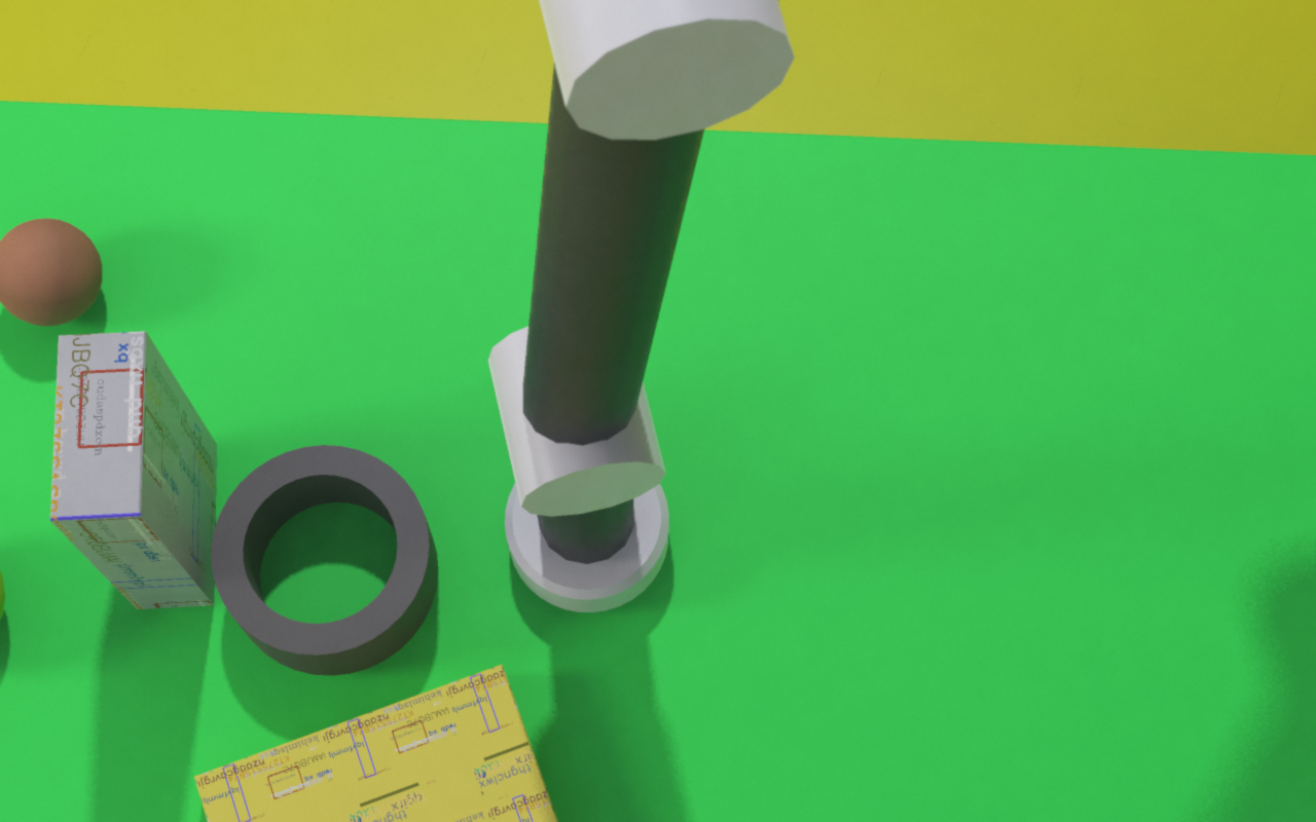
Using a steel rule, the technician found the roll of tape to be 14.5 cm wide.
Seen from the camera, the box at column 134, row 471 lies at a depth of 125.4 cm.
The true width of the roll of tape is 14.5 cm.
